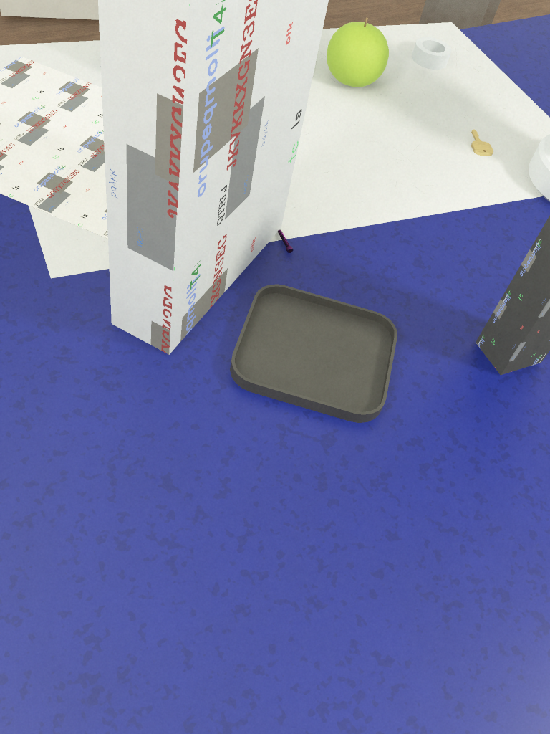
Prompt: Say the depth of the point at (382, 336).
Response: 61.4 cm.

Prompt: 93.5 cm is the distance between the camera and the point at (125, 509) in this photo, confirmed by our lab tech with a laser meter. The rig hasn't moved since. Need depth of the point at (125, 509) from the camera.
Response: 93.5 cm.

